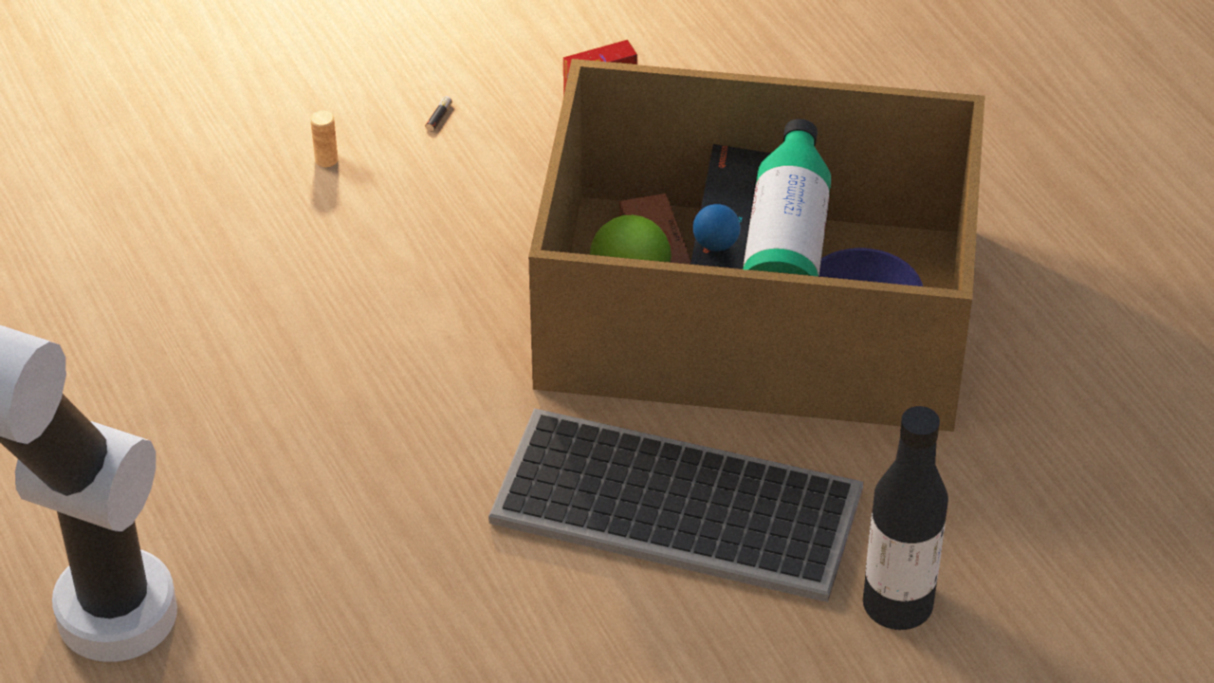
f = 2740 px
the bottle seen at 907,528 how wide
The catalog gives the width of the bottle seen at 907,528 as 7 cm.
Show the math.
Real size = 7.0 cm (as stated)
No estimate is needed, so the answer is 7.0 cm.
